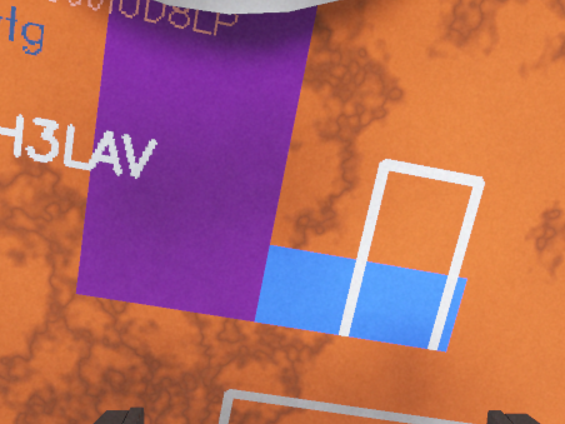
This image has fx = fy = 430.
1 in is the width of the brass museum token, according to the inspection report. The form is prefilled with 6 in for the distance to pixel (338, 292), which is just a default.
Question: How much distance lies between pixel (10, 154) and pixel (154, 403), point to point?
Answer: ~3.2 in.

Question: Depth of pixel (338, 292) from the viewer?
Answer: ~5 in.

